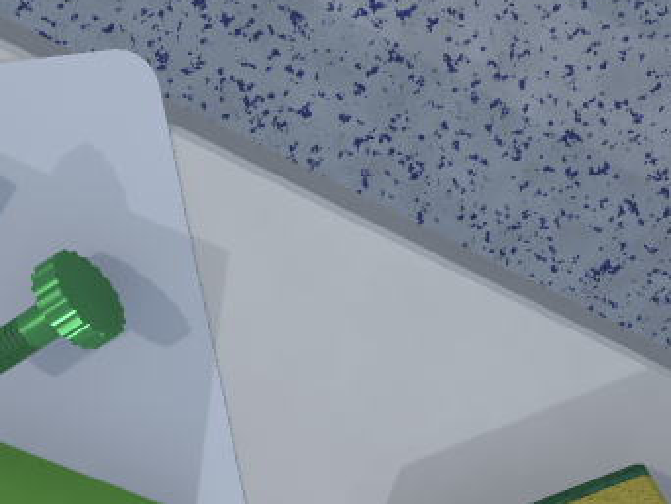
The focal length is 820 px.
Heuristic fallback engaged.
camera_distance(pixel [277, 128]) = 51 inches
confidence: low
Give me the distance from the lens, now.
41 inches

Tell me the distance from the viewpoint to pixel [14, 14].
40 inches

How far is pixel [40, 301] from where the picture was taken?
9 inches

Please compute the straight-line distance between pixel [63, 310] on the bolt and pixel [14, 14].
35 inches

